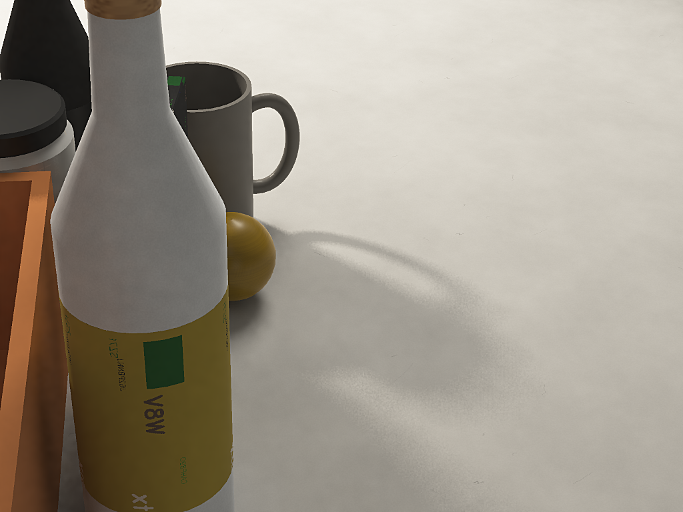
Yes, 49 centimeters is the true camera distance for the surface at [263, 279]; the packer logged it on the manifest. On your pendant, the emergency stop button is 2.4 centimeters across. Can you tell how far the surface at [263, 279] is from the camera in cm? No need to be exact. 49 centimeters
